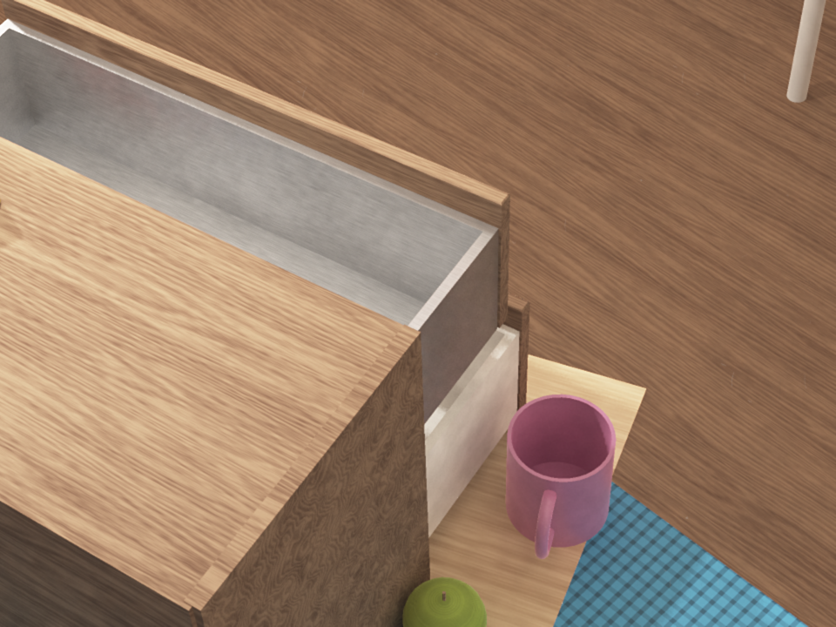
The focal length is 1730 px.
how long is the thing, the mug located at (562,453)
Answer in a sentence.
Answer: The true length of the mug located at (562,453), not its pixel size, is 0.12 m.
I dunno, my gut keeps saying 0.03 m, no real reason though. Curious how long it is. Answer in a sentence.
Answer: The longest visible dimension of the mug located at (562,453) is 0.12 m.
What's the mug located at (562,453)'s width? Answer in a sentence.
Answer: Measured across, the mug located at (562,453) comes to 0.08 m.
